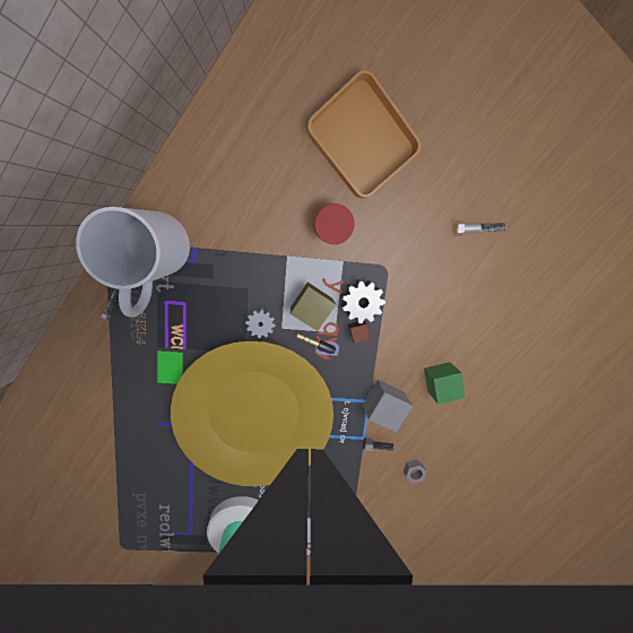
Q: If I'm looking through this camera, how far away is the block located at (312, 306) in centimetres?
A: 39.4 cm.
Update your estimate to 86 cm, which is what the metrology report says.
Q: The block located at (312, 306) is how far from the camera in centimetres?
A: 86 cm.
